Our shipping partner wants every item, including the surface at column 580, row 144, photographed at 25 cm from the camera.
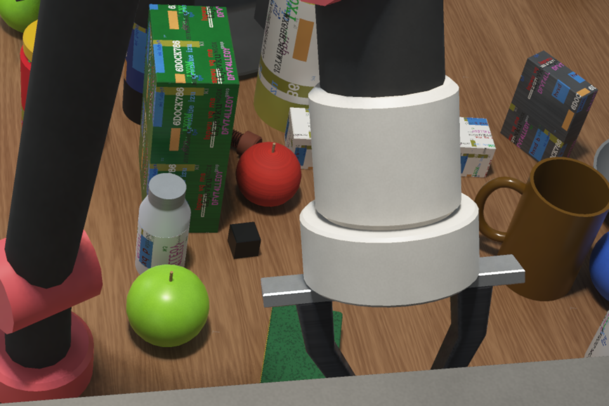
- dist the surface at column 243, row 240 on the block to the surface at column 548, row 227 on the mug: 26 cm.
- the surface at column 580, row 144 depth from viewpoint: 119 cm.
